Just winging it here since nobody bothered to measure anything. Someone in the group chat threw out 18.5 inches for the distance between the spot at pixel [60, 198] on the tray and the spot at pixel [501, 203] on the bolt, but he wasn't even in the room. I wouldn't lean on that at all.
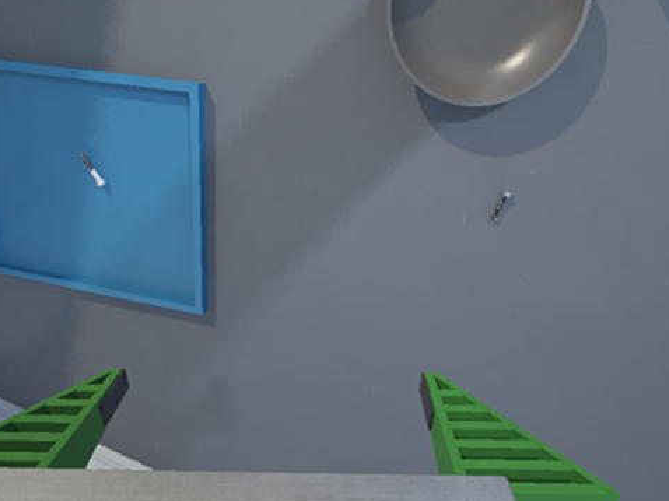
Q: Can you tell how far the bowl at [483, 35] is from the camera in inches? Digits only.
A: 12.1
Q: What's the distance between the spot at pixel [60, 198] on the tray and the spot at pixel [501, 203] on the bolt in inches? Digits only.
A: 15.5
